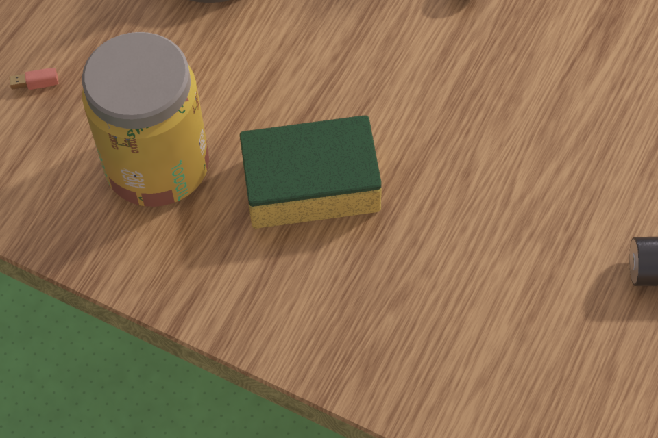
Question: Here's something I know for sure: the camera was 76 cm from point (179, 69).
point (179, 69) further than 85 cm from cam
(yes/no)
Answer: no

